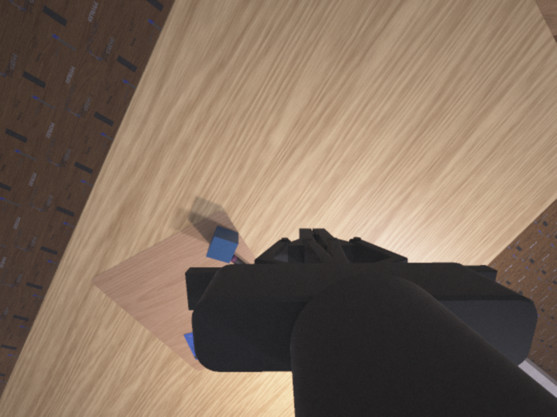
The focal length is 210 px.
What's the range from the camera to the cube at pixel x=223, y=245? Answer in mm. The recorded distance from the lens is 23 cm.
230

